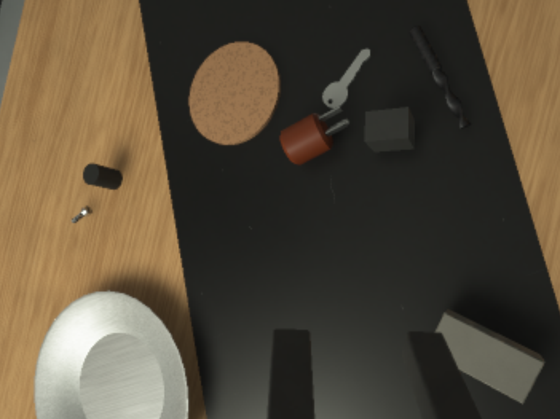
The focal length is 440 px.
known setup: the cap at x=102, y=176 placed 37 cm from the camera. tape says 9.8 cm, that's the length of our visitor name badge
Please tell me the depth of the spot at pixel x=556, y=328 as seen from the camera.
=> Approx. 23.5 cm
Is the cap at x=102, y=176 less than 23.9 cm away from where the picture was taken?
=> No
